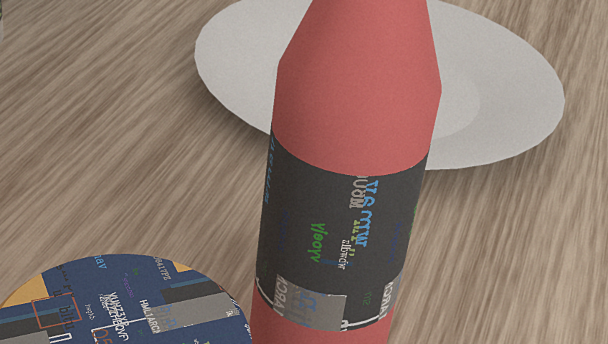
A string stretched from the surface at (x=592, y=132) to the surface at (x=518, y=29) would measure 139mm.
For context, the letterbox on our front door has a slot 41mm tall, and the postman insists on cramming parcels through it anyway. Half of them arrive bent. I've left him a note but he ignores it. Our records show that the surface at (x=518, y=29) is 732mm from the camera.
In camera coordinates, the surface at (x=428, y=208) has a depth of 535mm.
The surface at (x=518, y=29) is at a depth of 732mm.
